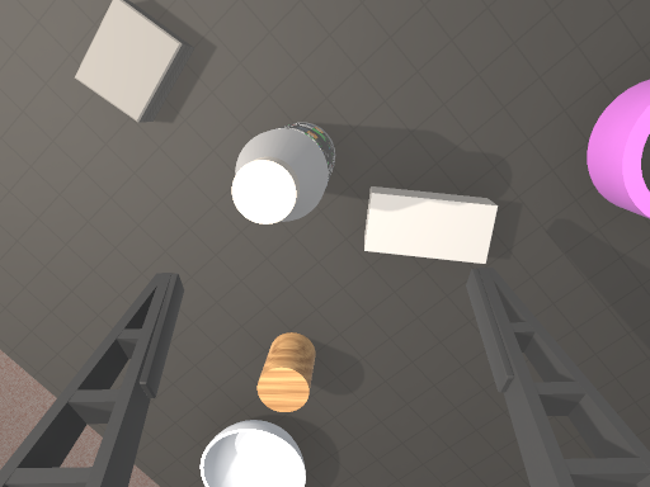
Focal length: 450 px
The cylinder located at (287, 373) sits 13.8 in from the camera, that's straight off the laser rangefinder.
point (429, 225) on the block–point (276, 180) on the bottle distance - 6.5 in.
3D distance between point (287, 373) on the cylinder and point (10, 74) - 12.5 in.
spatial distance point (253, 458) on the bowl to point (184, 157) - 11.5 in.
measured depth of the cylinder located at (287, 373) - 13.8 in.
